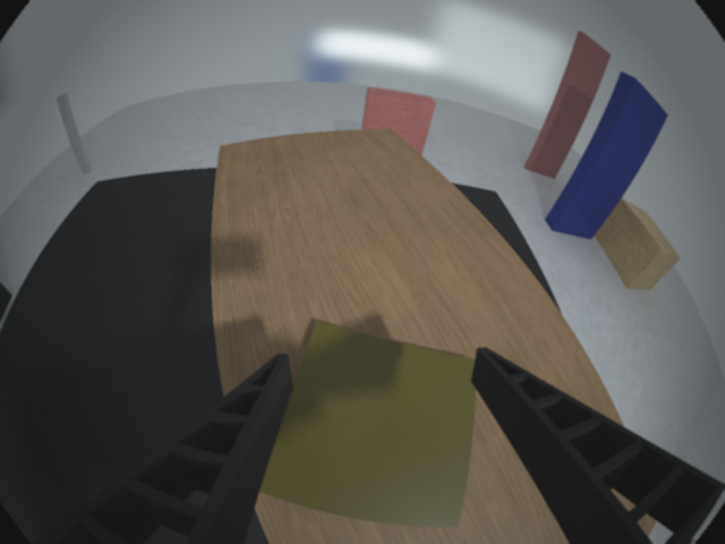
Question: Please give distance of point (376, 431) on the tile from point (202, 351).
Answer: 0.11 m

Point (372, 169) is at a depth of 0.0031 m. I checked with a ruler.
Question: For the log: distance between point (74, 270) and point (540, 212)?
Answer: 2.277 m

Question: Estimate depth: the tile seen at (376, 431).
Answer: 0.115 m

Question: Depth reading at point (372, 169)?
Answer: It looks closer to 0.283 m, so I'd double-check that 0.0031 m.

